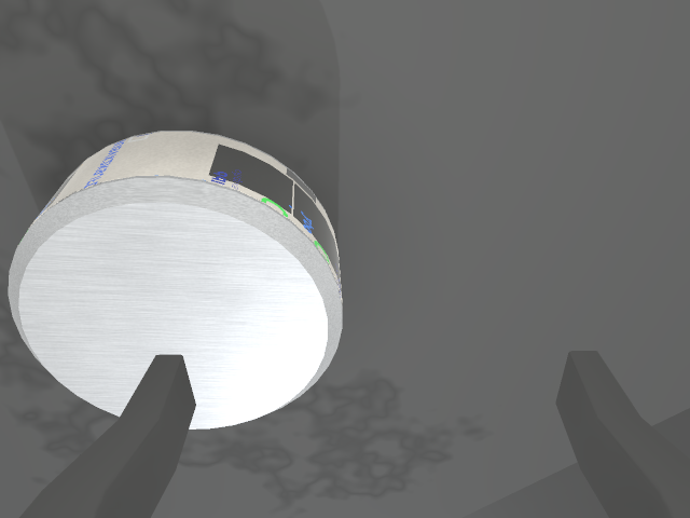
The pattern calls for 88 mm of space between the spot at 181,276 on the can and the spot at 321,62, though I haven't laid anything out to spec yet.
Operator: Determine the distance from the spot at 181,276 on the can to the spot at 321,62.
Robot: 64 mm
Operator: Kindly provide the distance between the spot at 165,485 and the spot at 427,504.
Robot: 180 mm
